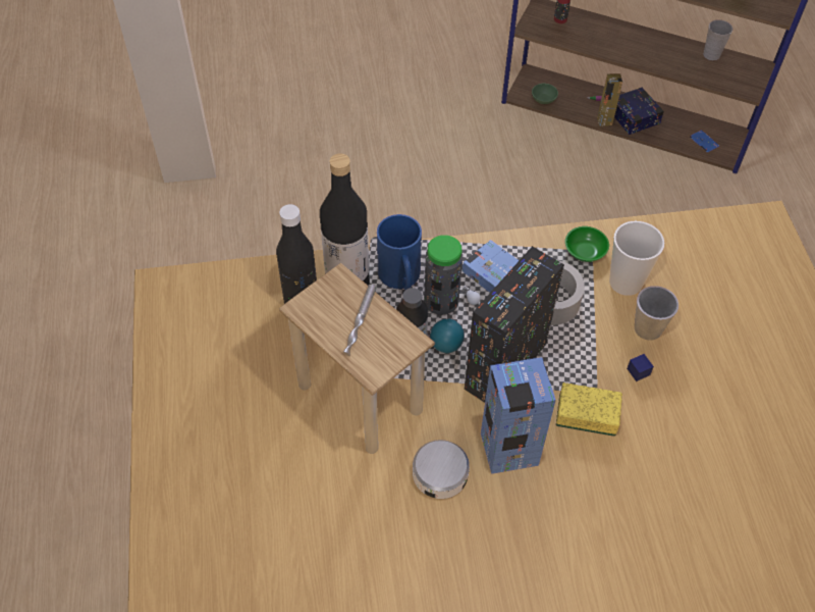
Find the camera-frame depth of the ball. It's 1.59 m away.
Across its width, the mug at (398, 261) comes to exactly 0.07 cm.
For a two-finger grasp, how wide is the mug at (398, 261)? It looks closer to 0.07 m, so I'd double-check that 0.07 cm.
